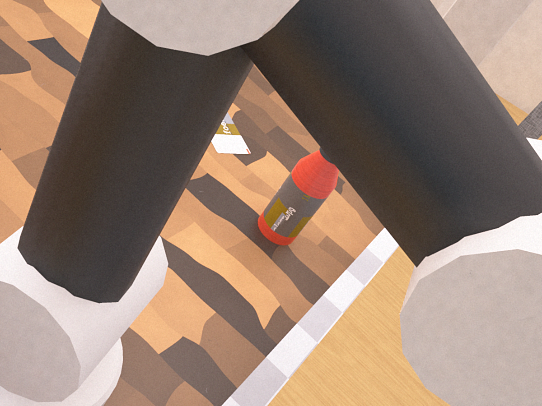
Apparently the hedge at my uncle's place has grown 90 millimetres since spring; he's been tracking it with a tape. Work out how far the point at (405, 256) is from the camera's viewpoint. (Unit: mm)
2322 millimetres

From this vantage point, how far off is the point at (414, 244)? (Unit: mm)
302 millimetres

